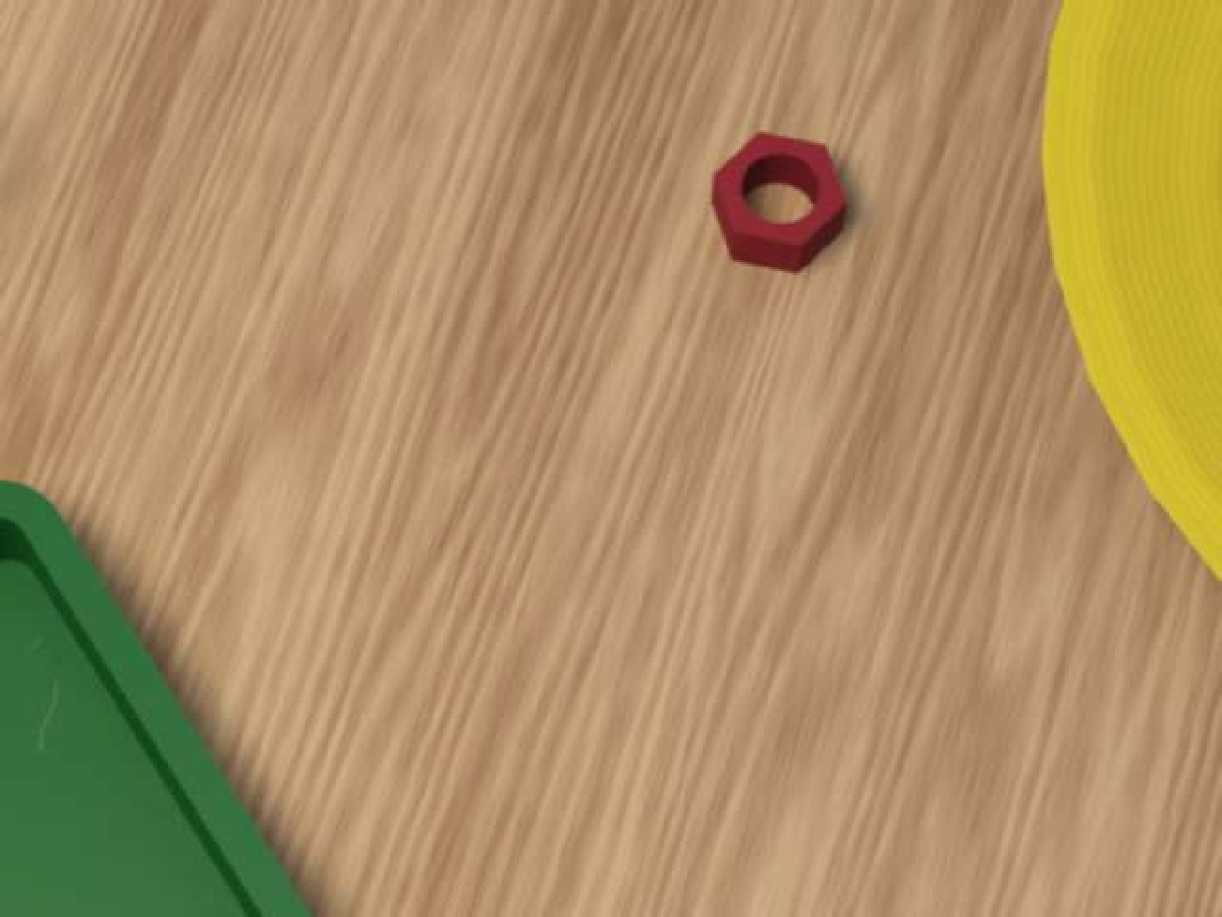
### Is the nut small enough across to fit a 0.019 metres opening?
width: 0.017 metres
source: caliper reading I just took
Yes.

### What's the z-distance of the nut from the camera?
0.555 metres.

